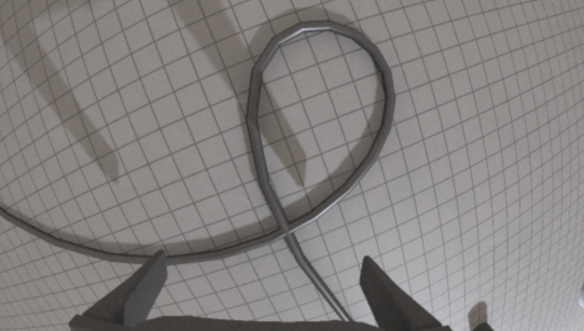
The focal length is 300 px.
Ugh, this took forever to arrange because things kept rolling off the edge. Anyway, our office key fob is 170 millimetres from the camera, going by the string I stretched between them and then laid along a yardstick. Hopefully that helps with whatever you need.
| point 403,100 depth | 136 millimetres |
